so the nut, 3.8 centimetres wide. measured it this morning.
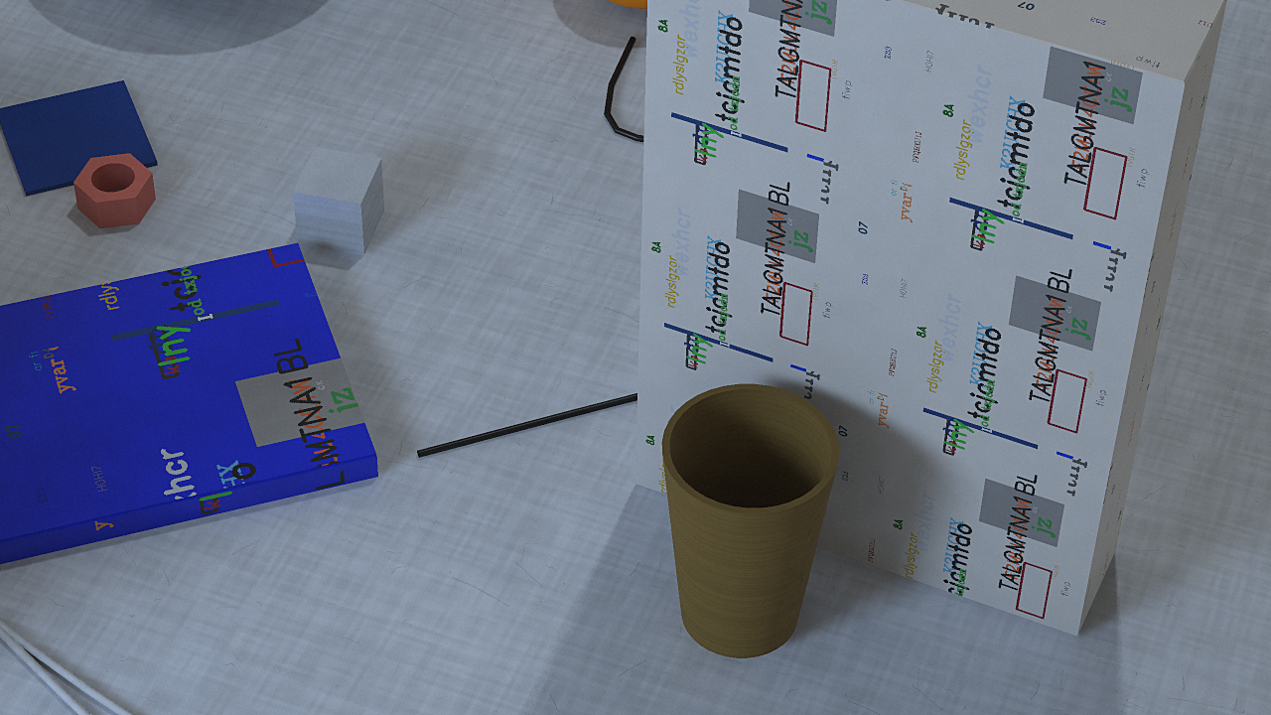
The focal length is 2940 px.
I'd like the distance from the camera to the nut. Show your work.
Actual span ≈ 3.8 cm (your figure)
Endpoints: (76, 195), (153, 186)
Span in the image = sqrt((153 - 76)^2 + (195 - 186)^2) = 78 px
Depth = focal length * actual span / span in the image = 2940 * 3.8 / 78 = 143.2 cm
